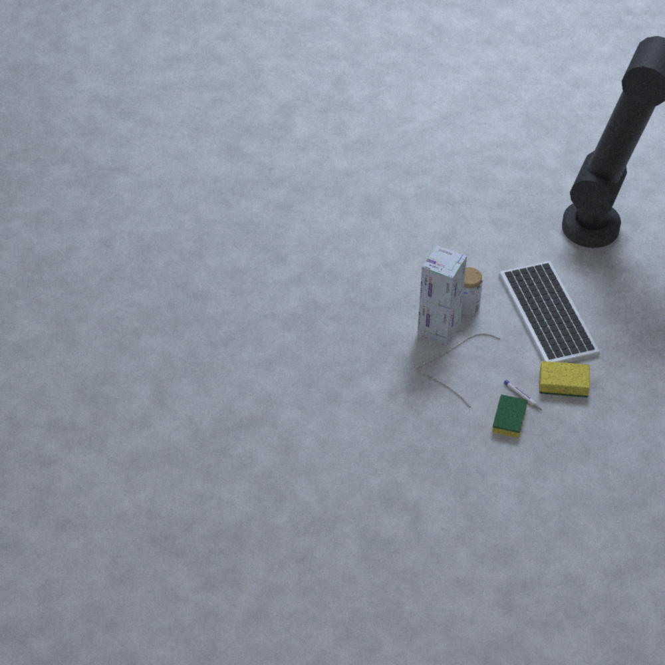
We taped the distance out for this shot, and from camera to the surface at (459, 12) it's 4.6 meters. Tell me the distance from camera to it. 4.6 meters
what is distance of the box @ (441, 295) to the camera 3.61 meters
